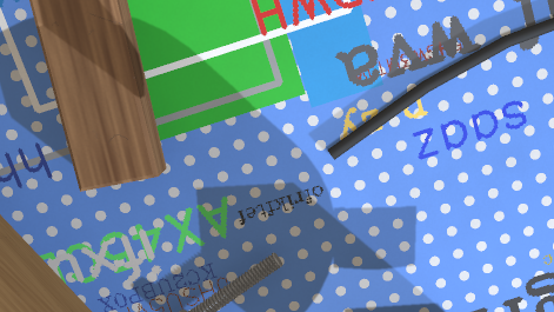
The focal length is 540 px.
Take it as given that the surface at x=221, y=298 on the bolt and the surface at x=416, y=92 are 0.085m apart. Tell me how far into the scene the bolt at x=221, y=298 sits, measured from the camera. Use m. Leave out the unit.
0.167
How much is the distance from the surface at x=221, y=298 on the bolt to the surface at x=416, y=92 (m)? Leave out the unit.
0.085
